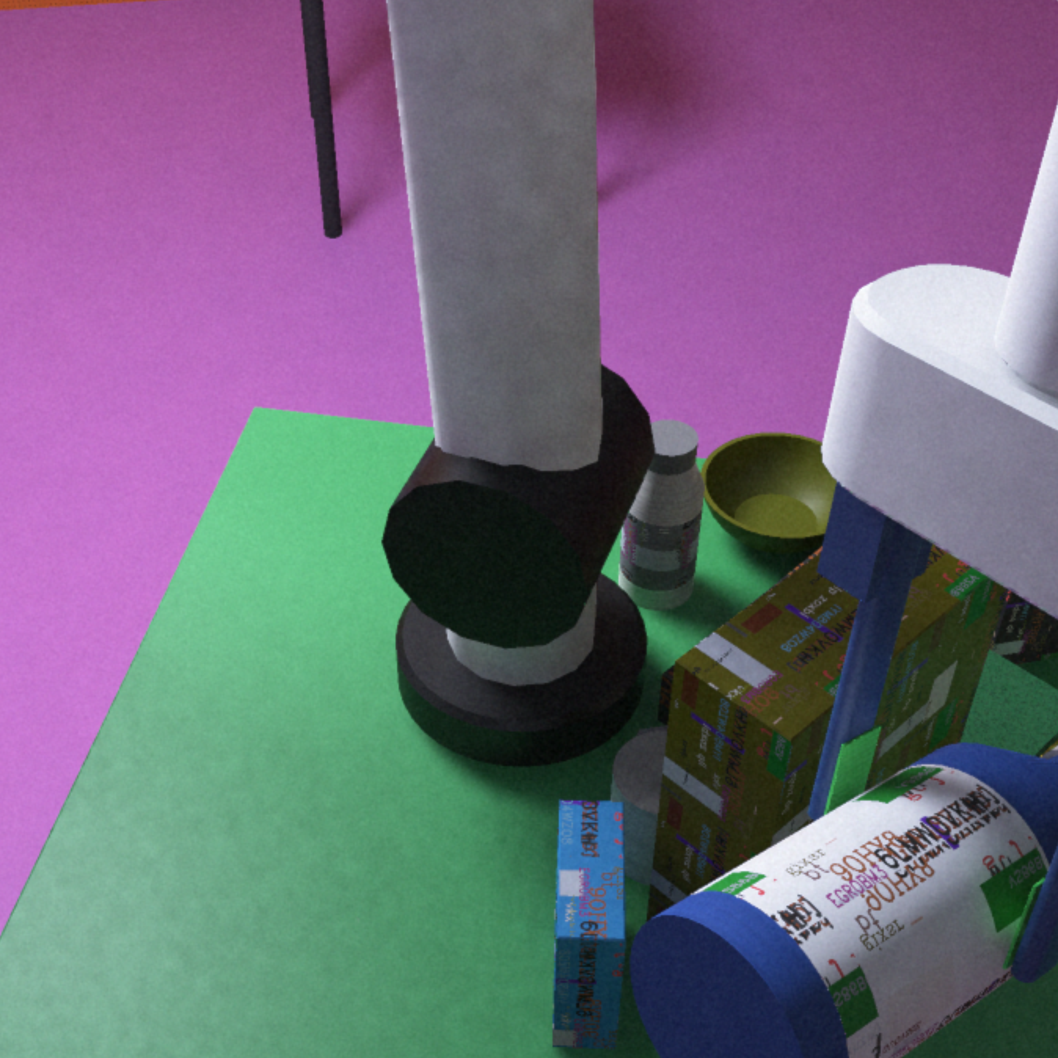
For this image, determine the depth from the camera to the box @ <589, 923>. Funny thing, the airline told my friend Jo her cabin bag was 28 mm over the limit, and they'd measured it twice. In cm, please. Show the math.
Real span ~ 10.9 cm
Opposite edges: (587, 1047), (593, 801)
Span in pixels = sqrt((593 - 587)**2 + (1047 - 801)**2) = 246 px
Focal length ~ 1600 px
Distance from the camera = focal length * real span / span in pixels = 1600 * 10.9 / 246 = 70.9 cm
